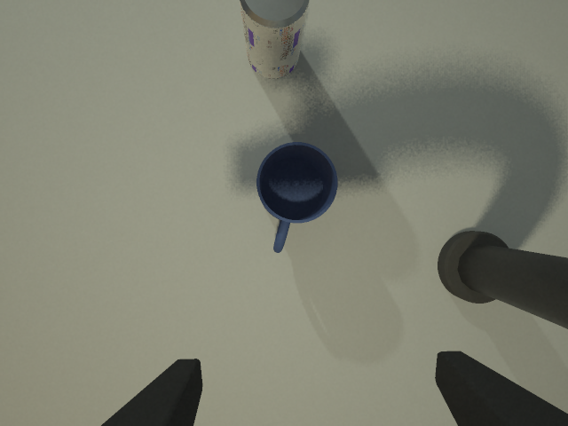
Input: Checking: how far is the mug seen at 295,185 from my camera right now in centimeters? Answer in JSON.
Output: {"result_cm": 42.2}
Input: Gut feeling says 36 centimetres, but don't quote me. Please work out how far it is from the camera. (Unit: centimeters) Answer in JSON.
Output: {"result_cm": 42.2}
